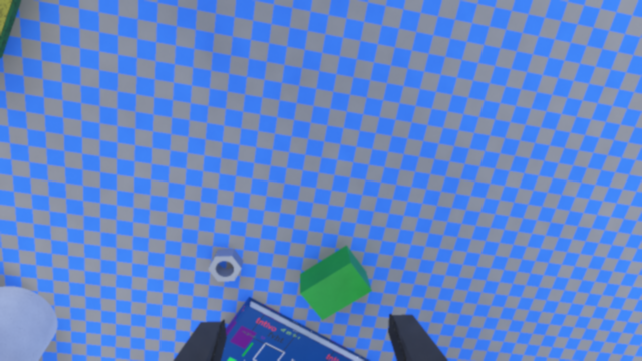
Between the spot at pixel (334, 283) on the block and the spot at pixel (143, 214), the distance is 5.2 in.
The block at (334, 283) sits 9.9 in from the camera.
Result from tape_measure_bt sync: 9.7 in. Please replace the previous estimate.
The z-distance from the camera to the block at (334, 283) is 9.7 in.
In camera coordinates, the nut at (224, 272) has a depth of 10.2 in.
